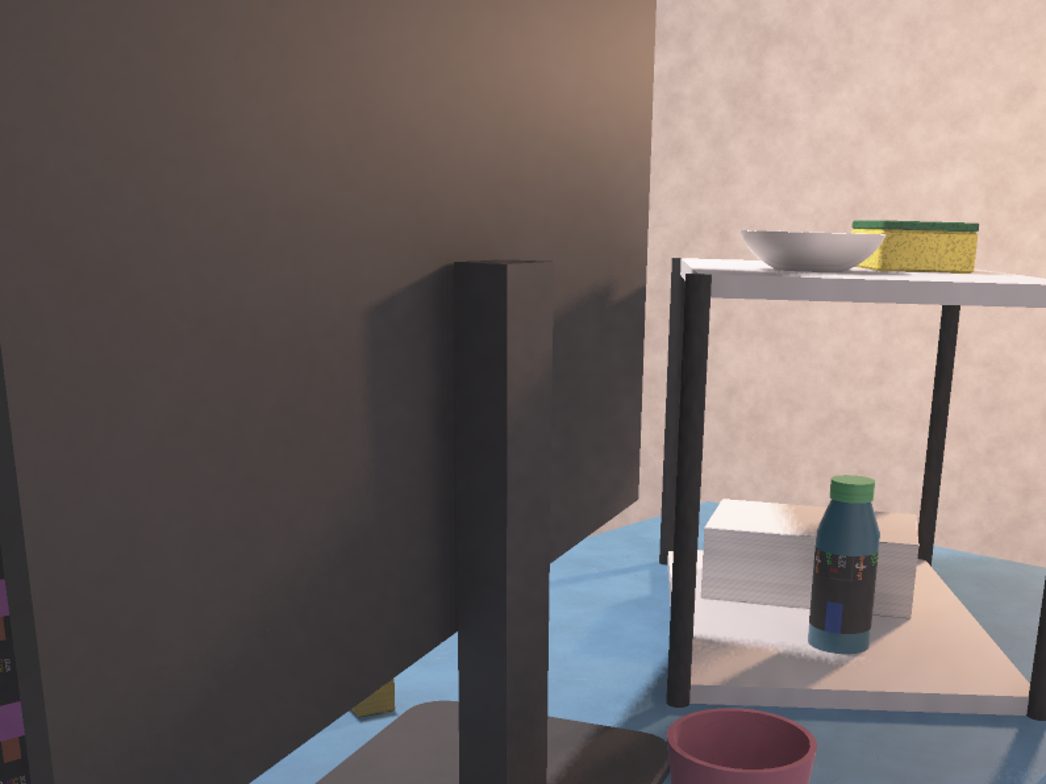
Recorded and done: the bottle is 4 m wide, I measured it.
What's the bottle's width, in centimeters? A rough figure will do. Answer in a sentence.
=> It looks closer to 4 cm, so I'd double-check that 4 m.
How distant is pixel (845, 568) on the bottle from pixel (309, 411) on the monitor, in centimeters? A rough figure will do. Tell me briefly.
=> 47 cm or so.
